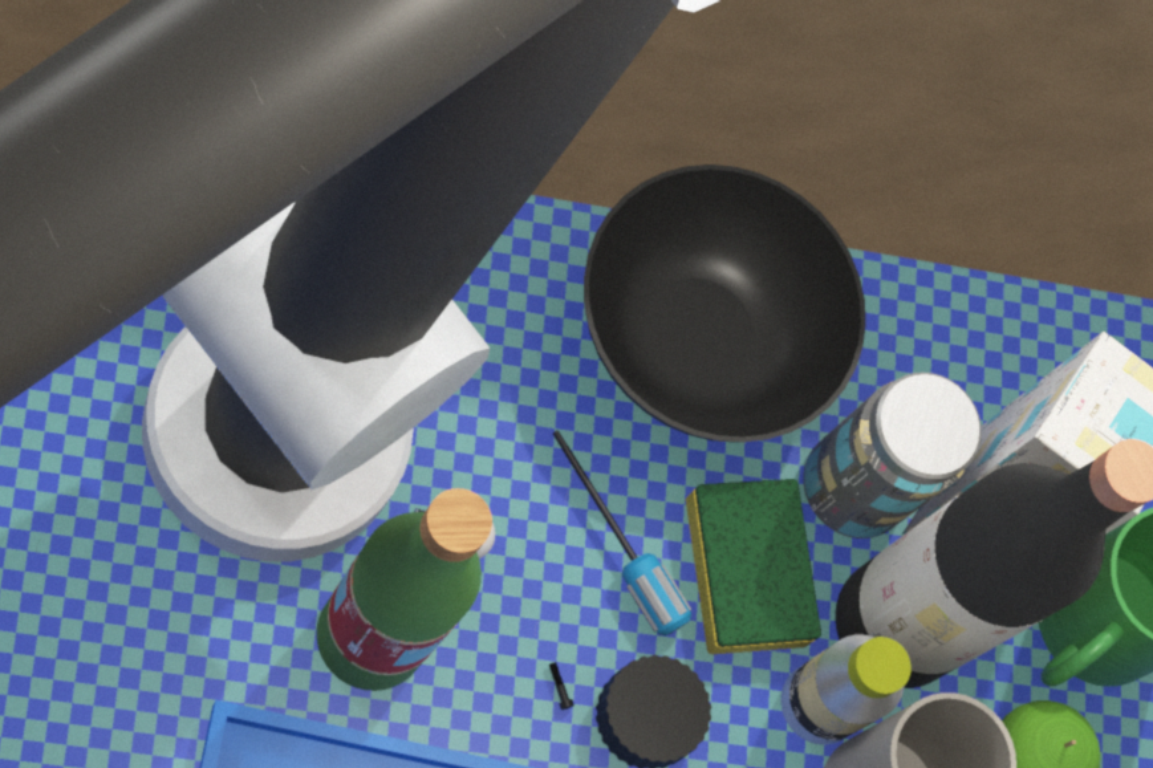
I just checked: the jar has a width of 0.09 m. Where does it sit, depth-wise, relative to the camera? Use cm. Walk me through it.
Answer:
True size ≈ 9.0 cm (as stated)
Edge pixels: (857, 408), (927, 502)
Size in the image = √((927 − 857)² + (502 − 408)²) = 117 px
Focal length ≈ 2620 px
Depth = focal length × true size / size in the image = 2620 × 9.0 / 117 = 201.5 cm
